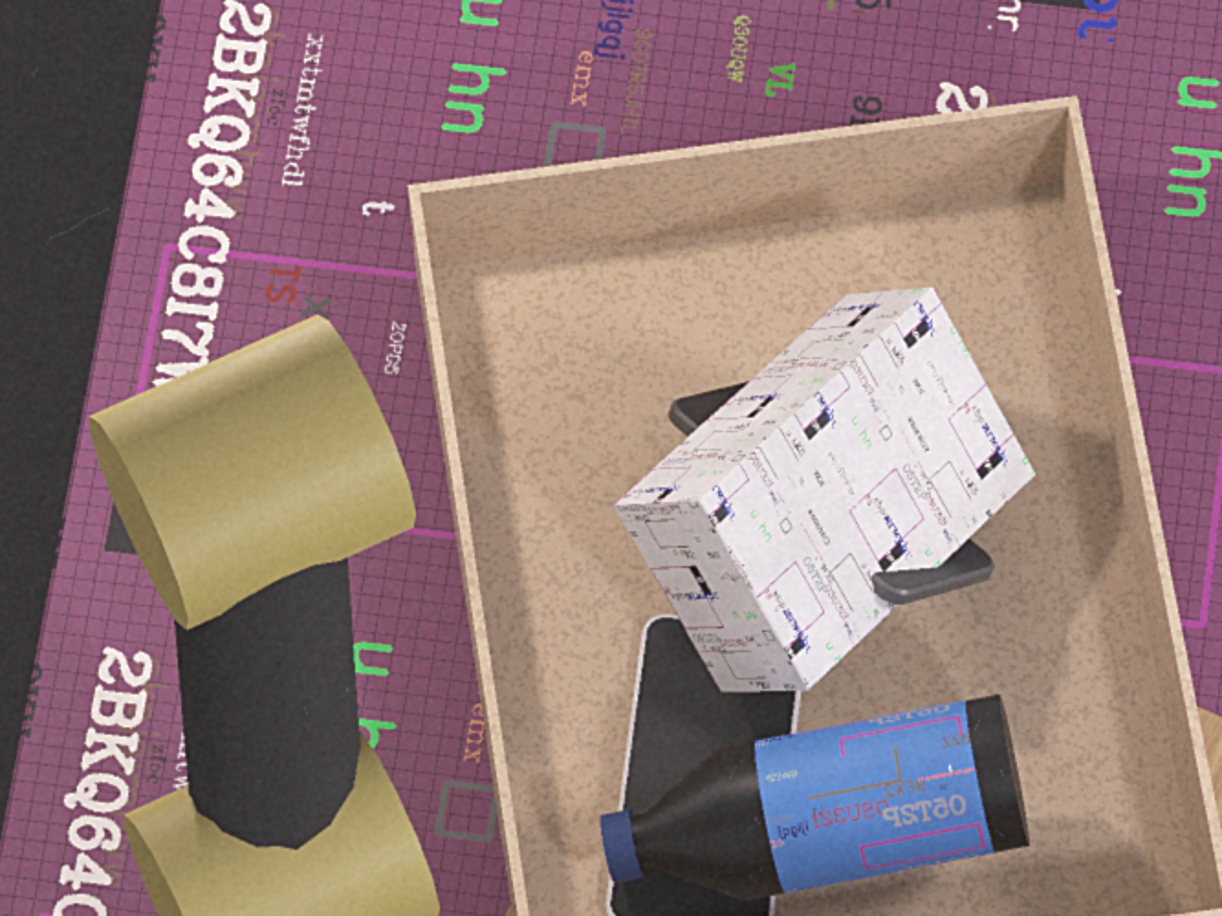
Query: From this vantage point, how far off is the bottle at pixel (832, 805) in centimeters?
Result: 294
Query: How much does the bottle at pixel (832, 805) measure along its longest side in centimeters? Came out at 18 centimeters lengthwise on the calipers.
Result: 18
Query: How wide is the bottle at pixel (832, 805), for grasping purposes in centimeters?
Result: 7
